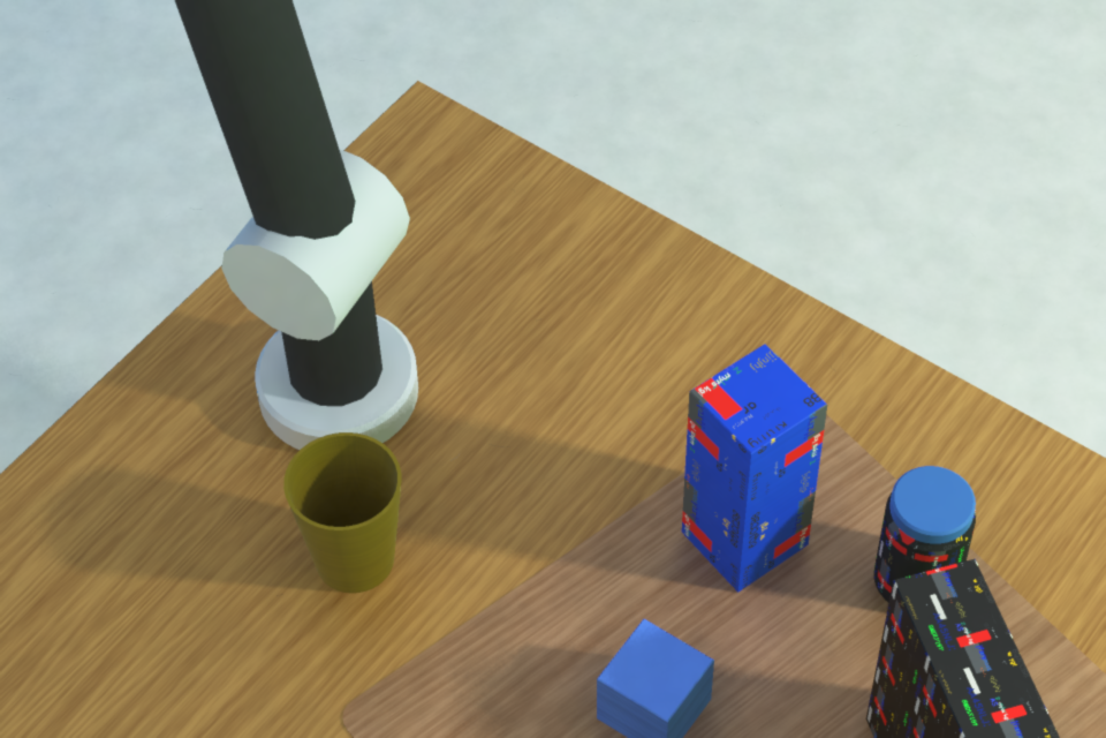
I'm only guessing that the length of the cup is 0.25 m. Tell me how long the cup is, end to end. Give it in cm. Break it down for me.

Depth: about 180.8 cm
Opposite edges: (323, 436), (384, 579)
Size in the image = sqrt((384 - 323)^2 + (579 - 436)^2) = 155 px
Focal length: about 2310 px
Actual size = depth * size in the image / focal length = 180.8 * 155 / 2310 = 12.1 cm
